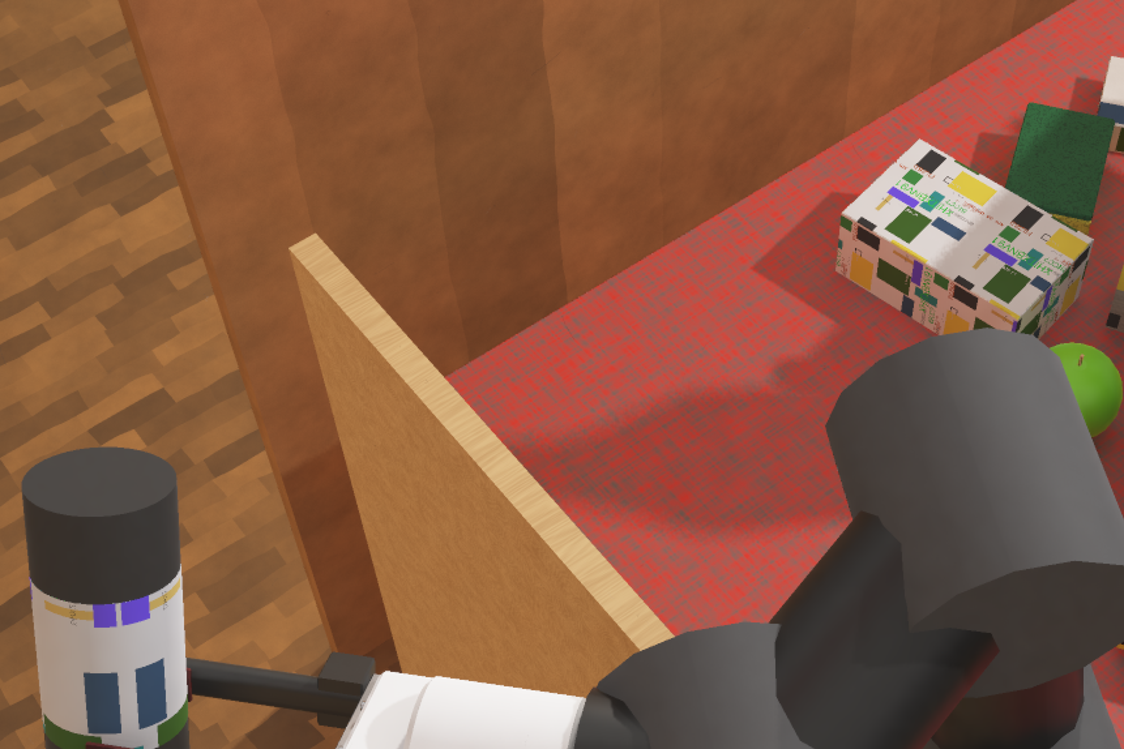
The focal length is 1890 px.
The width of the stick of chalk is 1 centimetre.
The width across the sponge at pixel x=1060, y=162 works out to 7 centimetres.
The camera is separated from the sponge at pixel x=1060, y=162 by 142 centimetres.
